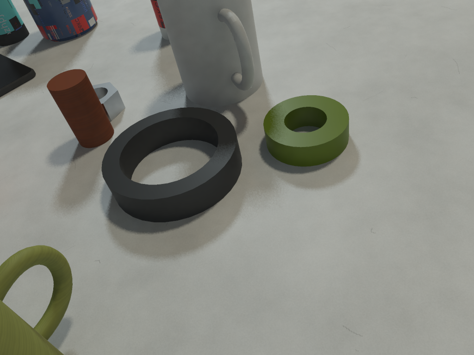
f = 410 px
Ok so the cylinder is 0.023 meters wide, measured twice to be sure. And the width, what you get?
0.023 meters
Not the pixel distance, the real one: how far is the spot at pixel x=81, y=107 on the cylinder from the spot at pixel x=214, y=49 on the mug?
about 0.086 meters
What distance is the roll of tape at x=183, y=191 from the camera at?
about 0.193 meters
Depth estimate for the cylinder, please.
about 0.242 meters
